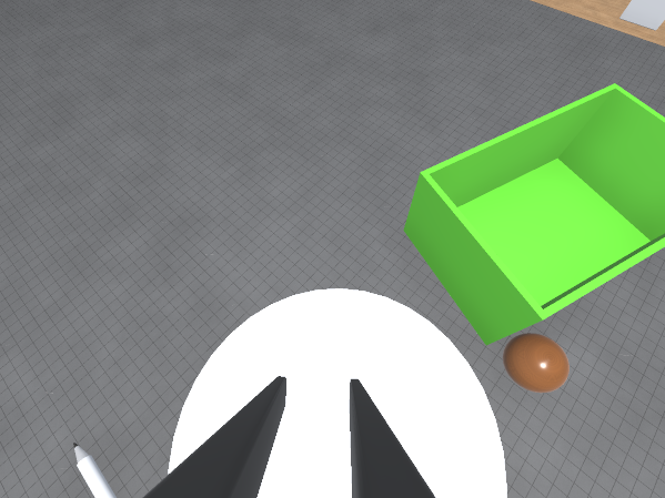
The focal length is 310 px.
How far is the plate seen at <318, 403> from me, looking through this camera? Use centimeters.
Around 24.5 centimetres.

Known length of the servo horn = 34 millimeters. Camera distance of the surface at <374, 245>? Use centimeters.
Around 30.9 centimetres.

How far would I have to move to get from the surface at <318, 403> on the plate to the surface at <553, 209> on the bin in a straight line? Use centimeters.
Around 29.4 centimetres.

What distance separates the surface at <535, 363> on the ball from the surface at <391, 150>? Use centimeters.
Around 25.7 centimetres.

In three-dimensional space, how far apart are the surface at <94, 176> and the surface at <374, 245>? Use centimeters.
Around 33.5 centimetres.

